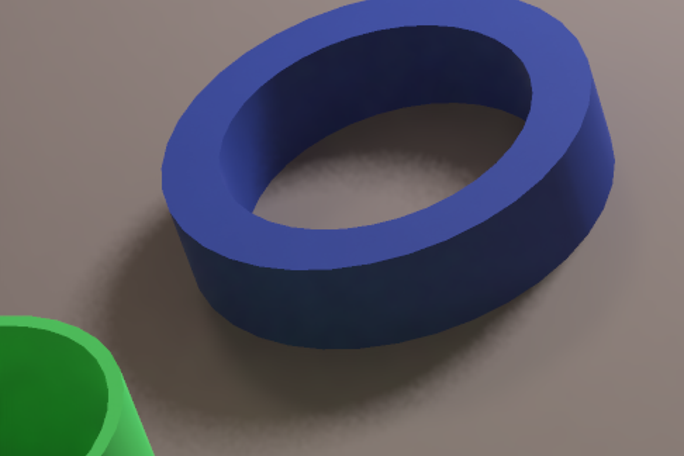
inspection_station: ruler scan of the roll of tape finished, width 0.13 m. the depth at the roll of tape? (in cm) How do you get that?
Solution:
Actual size = 13.0 cm (as stated)
Endpoints: (183, 244), (597, 94)
Size in pixels = √((597 − 183)² + (244 − 94)²) = 440 px
Focal length ≈ 4240 px
Depth = focal length × actual size ÷ size in pixels = 4240 × 13.0 ÷ 440 = 125.3 cm
